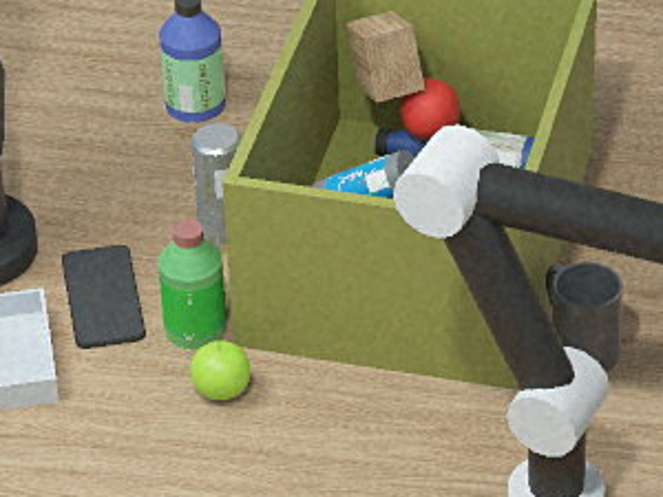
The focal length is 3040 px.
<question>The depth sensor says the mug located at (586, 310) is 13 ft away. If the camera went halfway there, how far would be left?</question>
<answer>6.5 ft.</answer>
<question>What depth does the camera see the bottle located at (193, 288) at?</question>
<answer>About 13.2 ft.</answer>
